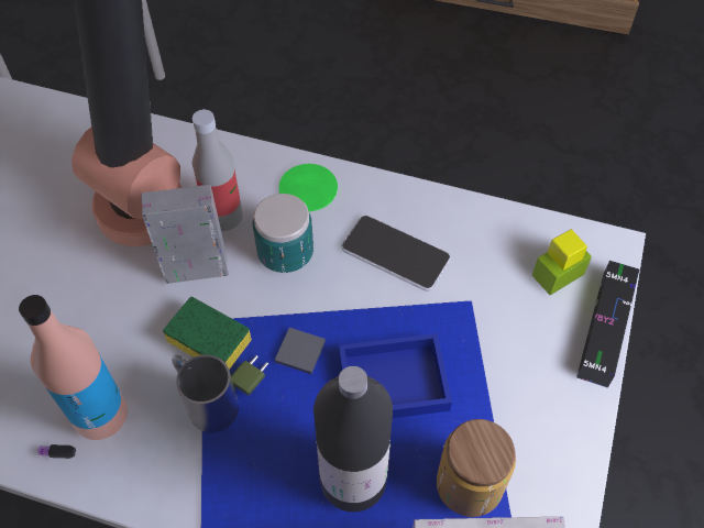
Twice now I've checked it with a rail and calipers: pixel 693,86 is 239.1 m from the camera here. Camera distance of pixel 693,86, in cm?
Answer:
239.1 m can't be right. It looks like about 239.1cm.
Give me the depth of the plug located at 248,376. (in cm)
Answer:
around 122cm
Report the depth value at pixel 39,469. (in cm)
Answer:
around 116.5cm
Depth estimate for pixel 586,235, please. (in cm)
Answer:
around 137cm
